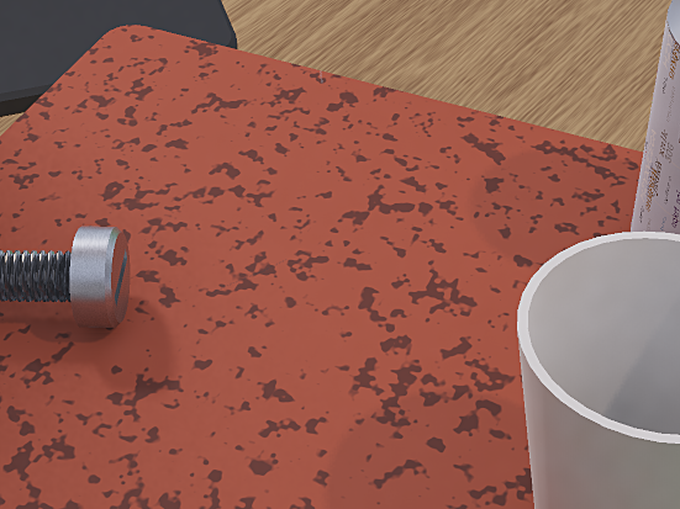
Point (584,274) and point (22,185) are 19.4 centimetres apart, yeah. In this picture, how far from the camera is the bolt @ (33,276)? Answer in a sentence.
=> It's 35.9 centimetres away.
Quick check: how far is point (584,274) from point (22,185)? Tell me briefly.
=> 19.4 centimetres
